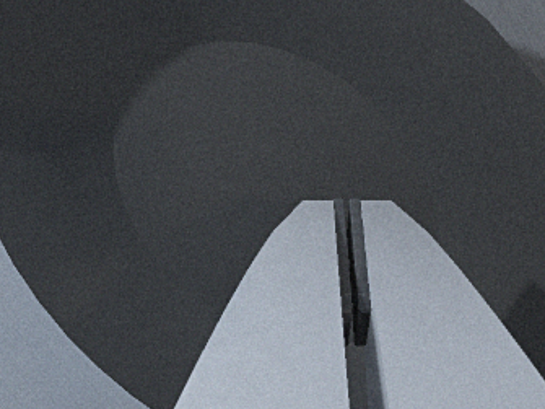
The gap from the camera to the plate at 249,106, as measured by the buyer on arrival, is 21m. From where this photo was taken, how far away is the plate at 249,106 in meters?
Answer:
Roughly 0.162m. The 21m figure must have the wrong number or unit.
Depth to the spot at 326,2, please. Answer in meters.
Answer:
0.127m, roughly.
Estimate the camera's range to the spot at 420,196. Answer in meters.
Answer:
Roughly 0.155m.
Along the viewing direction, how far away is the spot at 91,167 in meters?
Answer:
Its depth is about 0.199m.
